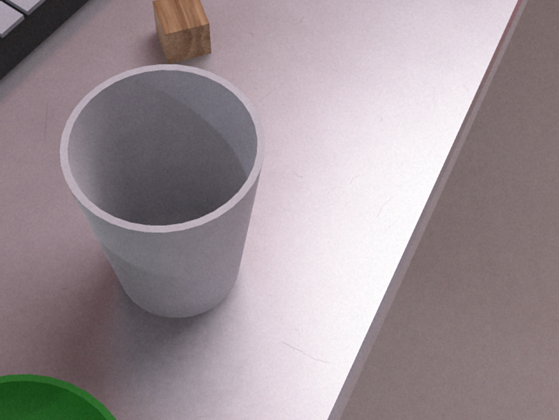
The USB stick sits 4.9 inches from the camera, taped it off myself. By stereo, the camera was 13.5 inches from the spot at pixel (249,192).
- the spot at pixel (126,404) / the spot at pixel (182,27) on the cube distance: 6 inches
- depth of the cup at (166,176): 15.9 inches
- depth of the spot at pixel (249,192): 13.5 inches
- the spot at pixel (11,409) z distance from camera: 14.7 inches
